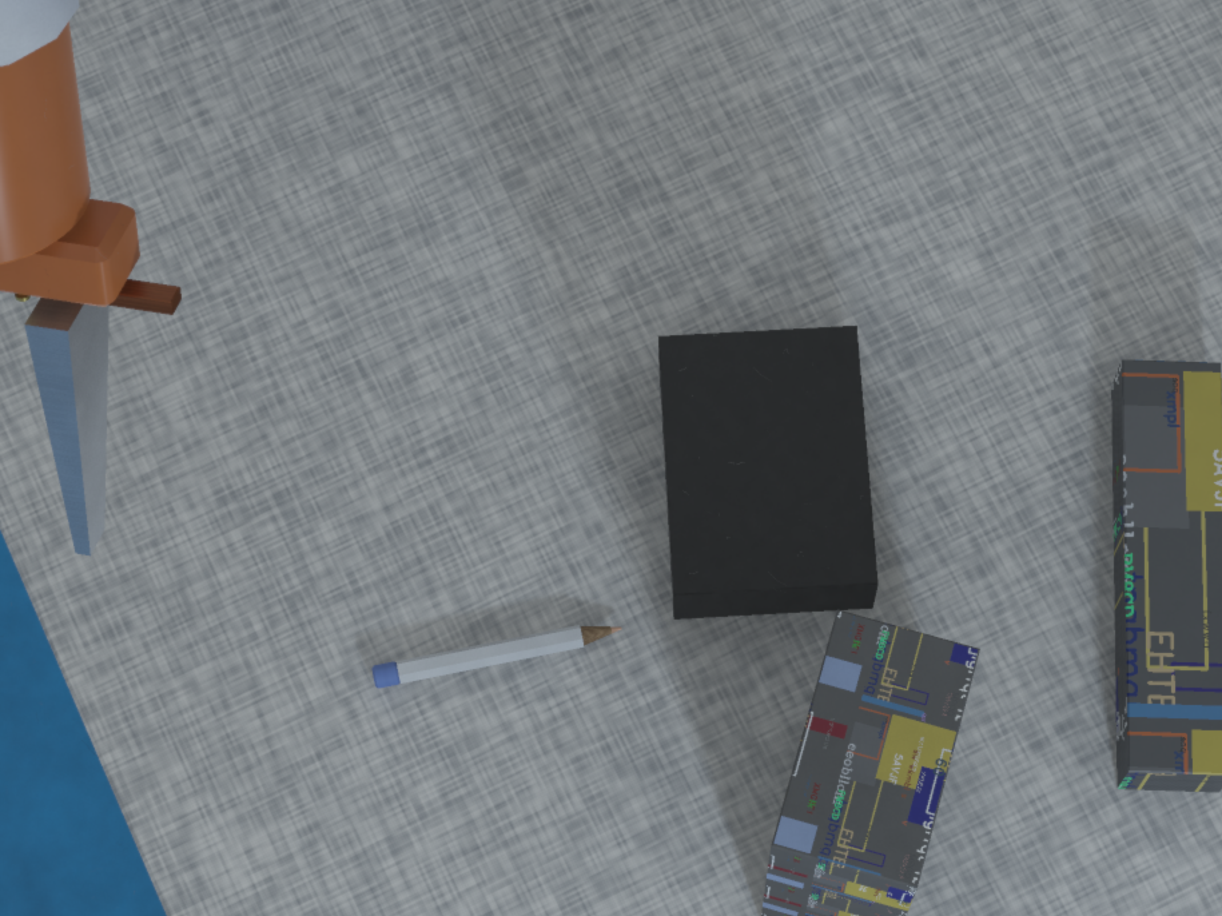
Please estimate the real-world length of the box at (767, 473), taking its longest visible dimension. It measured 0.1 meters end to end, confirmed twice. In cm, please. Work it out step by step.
Actual span = 10.0 cm (your figure)
There's nothing to calculate: the length is 10.0 cm.
